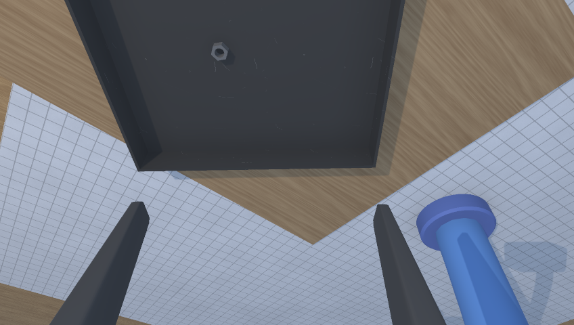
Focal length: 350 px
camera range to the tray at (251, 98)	337 mm
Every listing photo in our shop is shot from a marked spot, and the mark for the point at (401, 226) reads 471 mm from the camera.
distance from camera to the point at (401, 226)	471 mm
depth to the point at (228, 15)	286 mm
